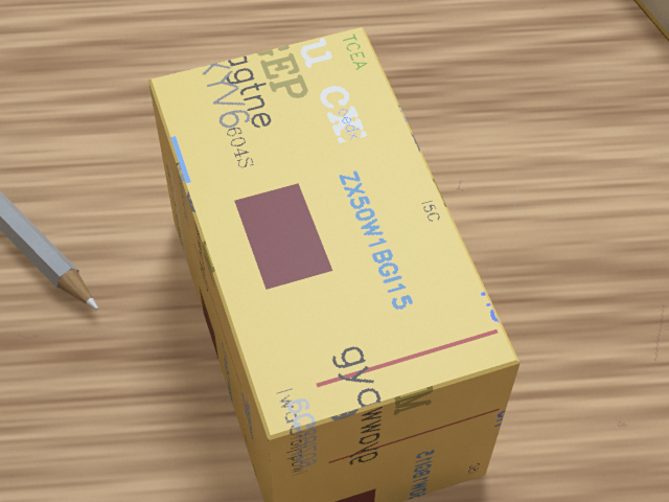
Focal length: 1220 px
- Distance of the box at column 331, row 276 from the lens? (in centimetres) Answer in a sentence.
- Relative to the camera, the box at column 331, row 276 sits at a depth of 31 centimetres.
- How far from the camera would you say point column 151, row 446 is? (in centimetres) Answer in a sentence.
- The camera sees point column 151, row 446 at a depth of 36.5 centimetres.
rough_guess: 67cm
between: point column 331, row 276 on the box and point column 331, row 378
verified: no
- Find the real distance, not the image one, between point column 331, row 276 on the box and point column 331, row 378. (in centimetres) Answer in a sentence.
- The 3D distance between point column 331, row 276 on the box and point column 331, row 378 comes to 2.9 centimetres.
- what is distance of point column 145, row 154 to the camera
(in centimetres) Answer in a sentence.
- Relative to the camera, point column 145, row 154 sits at a depth of 42.2 centimetres.
